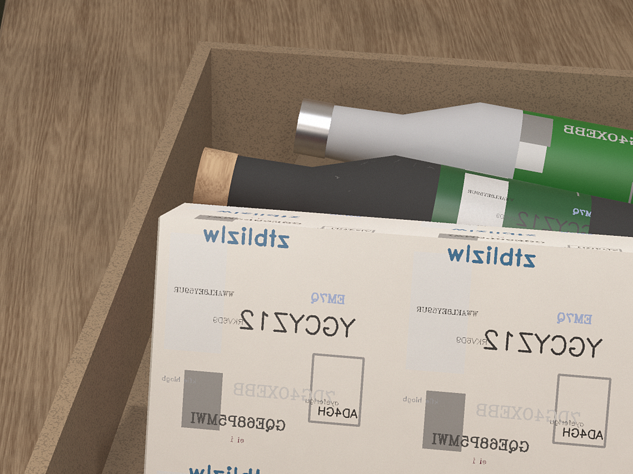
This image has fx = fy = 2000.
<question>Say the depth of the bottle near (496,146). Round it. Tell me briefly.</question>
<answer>The distance from the camera to the bottle near (496,146) is 104 cm.</answer>
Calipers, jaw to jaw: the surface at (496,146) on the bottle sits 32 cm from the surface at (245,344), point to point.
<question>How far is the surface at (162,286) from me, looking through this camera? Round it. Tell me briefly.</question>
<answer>Seen from the camera, the surface at (162,286) lies at a depth of 75 cm.</answer>
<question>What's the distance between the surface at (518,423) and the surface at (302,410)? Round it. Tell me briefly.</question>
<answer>Measured in 3D, the distance from the surface at (518,423) to the surface at (302,410) is 8 cm.</answer>
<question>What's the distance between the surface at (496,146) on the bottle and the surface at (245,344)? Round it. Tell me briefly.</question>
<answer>From the surface at (496,146) on the bottle to the surface at (245,344) it is 32 cm.</answer>
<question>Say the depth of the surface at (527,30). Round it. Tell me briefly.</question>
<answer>The surface at (527,30) is at a depth of 135 cm.</answer>
